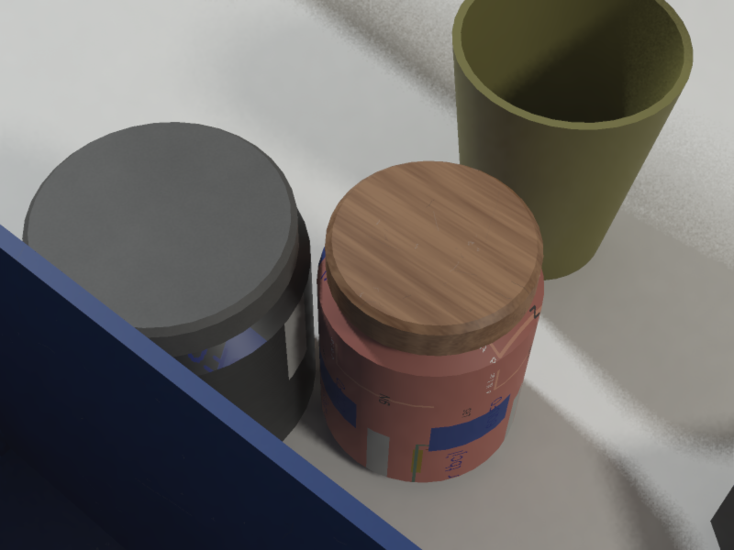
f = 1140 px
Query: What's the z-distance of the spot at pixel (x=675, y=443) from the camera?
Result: Approximately 16in.
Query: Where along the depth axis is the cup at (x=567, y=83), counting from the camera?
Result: The depth is 17in.
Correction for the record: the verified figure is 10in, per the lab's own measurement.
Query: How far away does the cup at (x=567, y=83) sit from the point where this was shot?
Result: 10in, as you mentioned.
